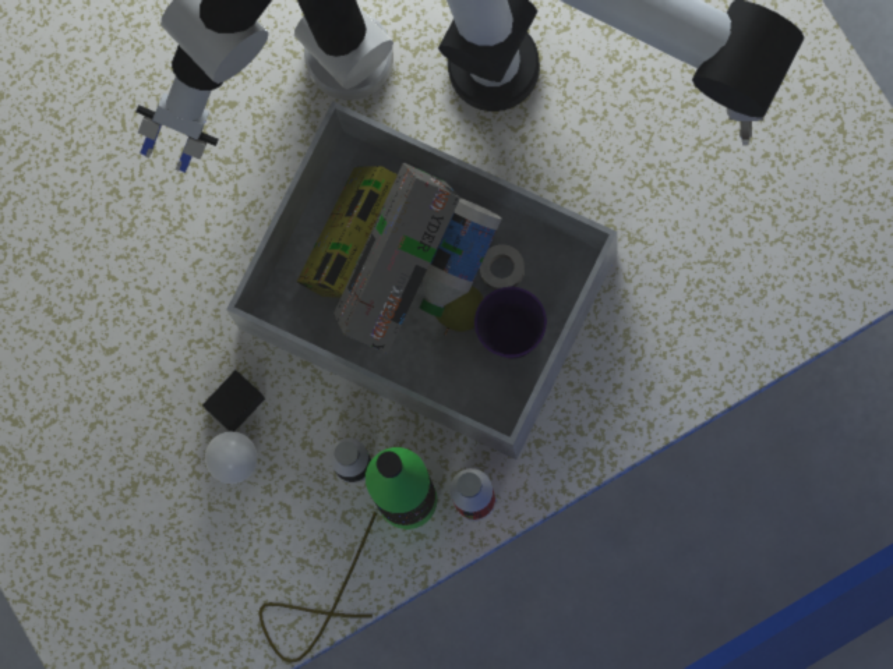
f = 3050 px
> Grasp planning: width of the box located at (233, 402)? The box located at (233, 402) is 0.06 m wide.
0.06 m.
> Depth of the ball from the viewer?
3.72 m.
